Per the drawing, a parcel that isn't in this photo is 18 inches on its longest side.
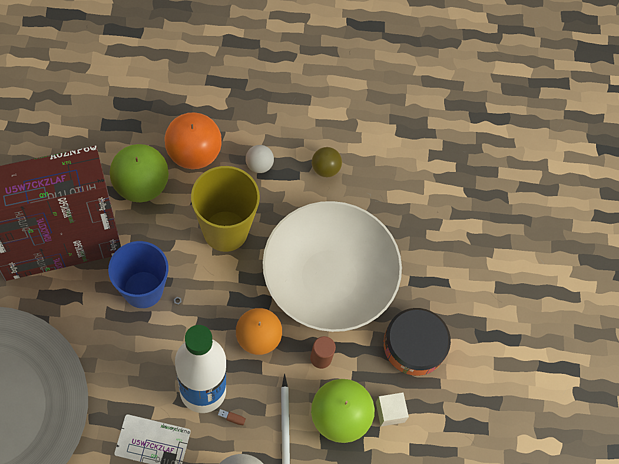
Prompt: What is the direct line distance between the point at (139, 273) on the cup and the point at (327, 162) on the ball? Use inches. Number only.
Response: 11.8

